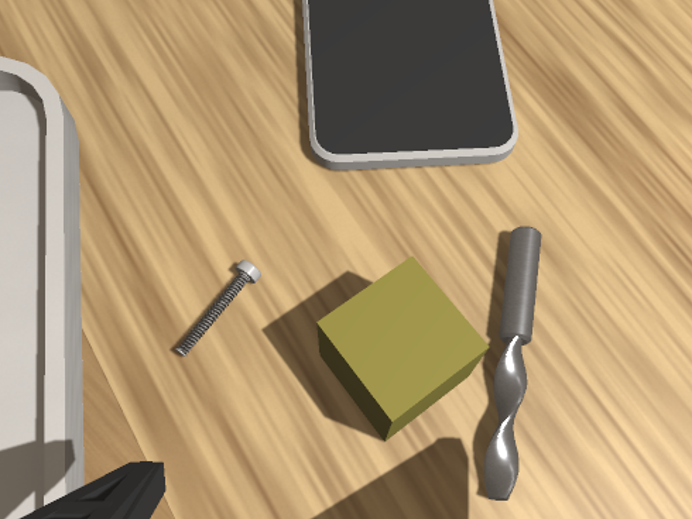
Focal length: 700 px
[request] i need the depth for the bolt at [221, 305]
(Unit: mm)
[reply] The depth is 207 mm.
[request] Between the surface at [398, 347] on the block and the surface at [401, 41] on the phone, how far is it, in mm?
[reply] Straight line: 119 mm.
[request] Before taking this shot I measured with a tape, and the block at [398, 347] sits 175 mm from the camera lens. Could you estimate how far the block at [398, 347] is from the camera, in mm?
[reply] The depth is 175 mm.
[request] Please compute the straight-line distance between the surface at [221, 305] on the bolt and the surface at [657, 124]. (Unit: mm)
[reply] Straight line: 161 mm.
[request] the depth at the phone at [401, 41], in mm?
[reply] That's 242 mm.
